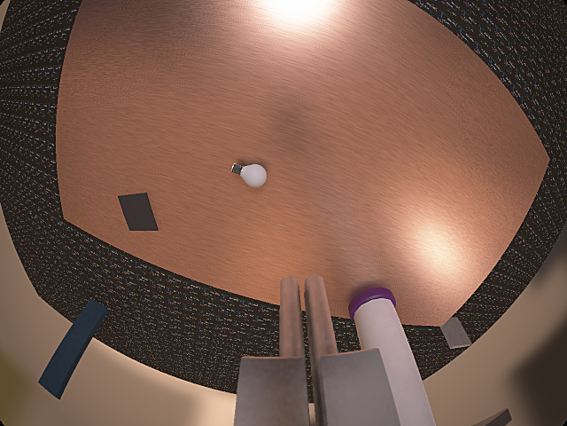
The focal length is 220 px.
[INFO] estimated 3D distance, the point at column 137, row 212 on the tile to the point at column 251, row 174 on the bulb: 0.2 m.
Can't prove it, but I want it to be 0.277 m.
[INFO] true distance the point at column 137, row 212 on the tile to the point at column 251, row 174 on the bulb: 0.2 m.
